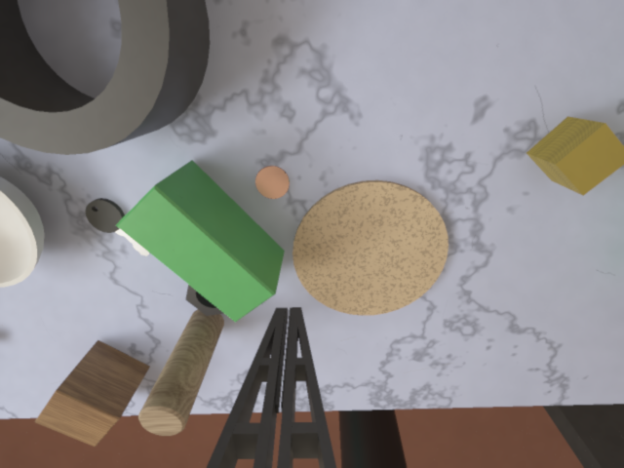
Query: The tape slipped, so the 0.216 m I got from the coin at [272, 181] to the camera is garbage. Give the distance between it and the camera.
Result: about 0.19 m
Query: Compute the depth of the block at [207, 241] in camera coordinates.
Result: about 0.156 m
